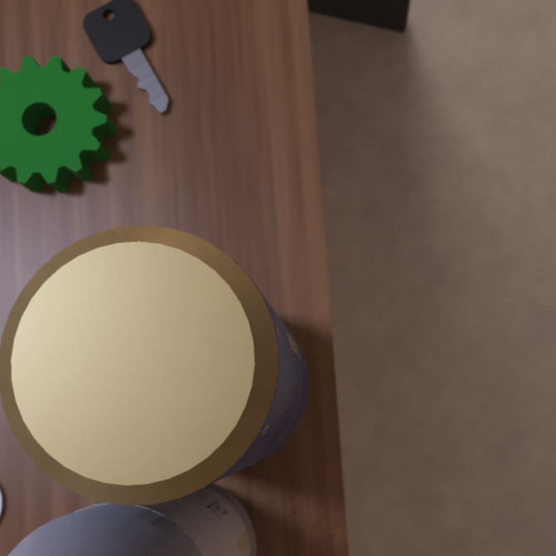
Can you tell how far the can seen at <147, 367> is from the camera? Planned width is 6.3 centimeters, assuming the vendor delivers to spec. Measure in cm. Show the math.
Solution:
Actual size ≈ 5.3 cm
Edge pixels: (11, 427), (267, 302)
Apparent size = √((267 - 11)² + (427 - 302)²) = 285 px
Focal length ≈ 900 px
Depth = focal length · actual size / apparent size = 900 · 5.3 / 285 = 16.7 cm
